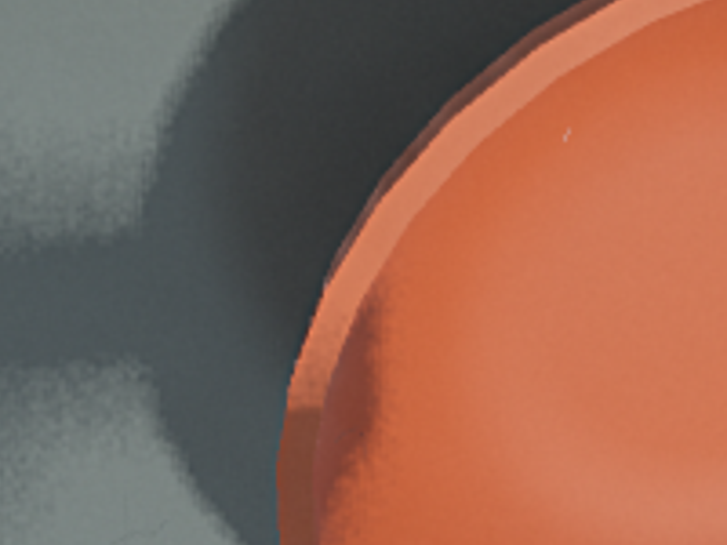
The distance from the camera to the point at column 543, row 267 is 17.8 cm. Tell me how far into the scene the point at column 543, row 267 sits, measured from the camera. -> 17.8 cm
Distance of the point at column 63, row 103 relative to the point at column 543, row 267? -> 4.8 cm
